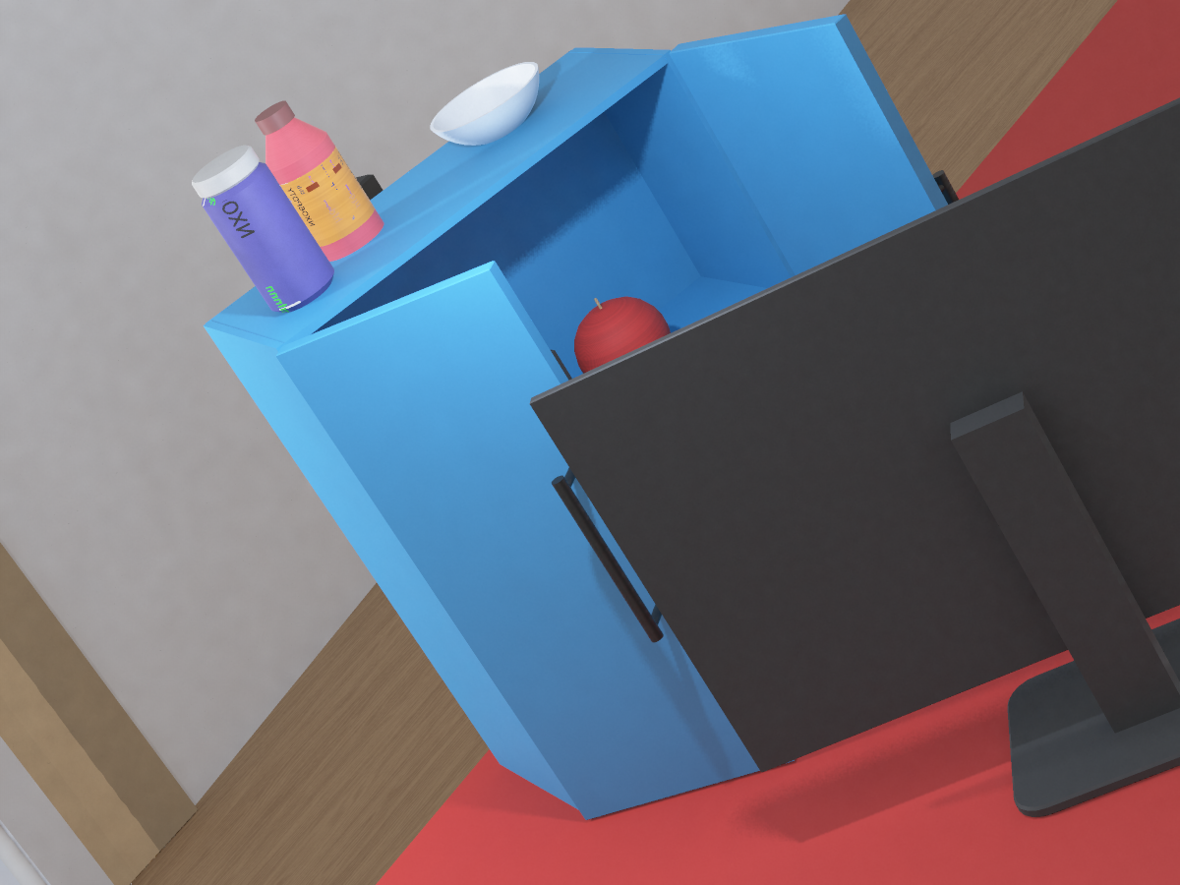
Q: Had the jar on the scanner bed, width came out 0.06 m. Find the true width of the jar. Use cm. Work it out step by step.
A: Physical span = 6.0 cm (your figure)
There's nothing to calculate: the width is 6.0 cm.
